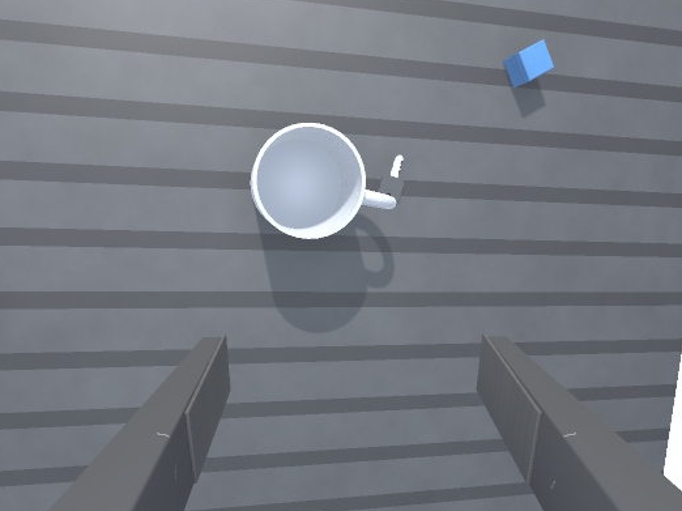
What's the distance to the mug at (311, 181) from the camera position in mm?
414 millimetres
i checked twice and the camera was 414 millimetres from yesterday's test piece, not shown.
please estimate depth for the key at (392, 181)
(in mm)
432 millimetres
